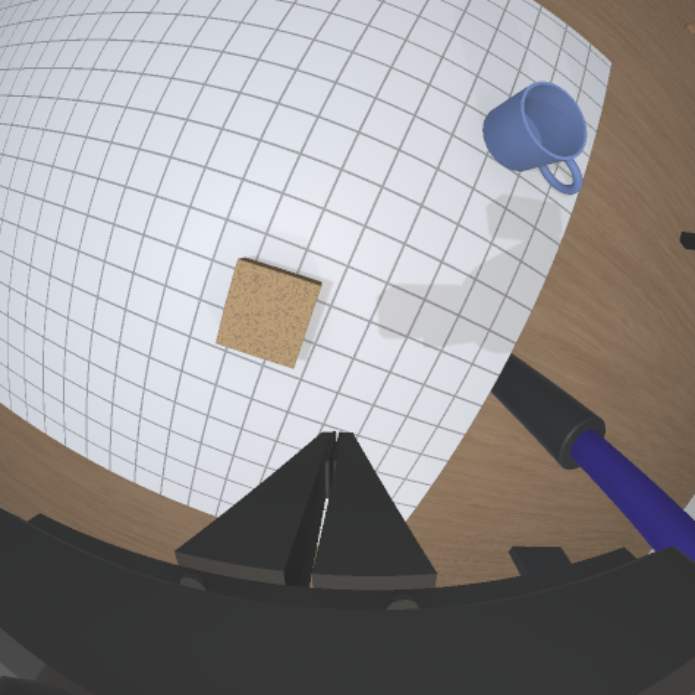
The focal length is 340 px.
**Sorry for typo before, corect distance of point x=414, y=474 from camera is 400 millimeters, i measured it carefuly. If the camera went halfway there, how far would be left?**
That comes to 200 millimeters.

